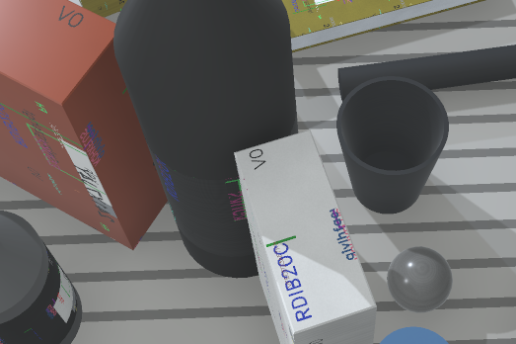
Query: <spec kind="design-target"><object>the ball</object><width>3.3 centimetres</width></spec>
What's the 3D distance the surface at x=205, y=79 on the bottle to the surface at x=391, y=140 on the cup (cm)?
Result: Around 26.5 centimetres.
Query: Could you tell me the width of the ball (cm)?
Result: Around 4.1 centimetres.
